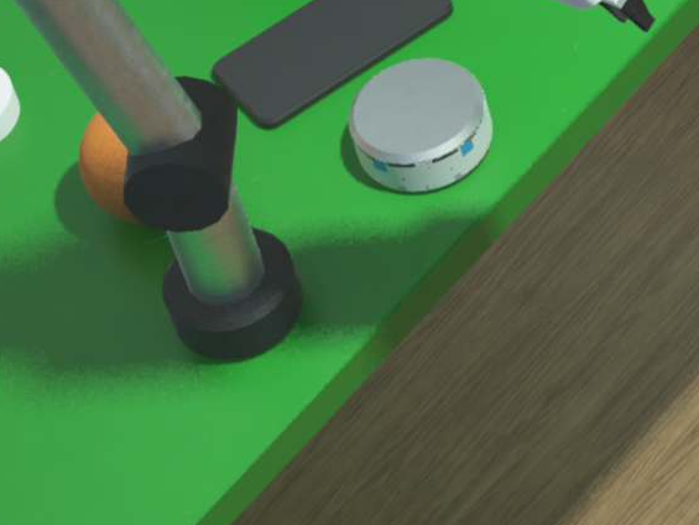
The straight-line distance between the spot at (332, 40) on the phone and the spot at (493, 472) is 0.63 meters.
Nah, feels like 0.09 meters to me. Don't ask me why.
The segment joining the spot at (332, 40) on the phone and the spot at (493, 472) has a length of 0.63 meters.
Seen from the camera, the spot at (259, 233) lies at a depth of 2.63 meters.
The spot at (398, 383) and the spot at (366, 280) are 0.74 meters apart.
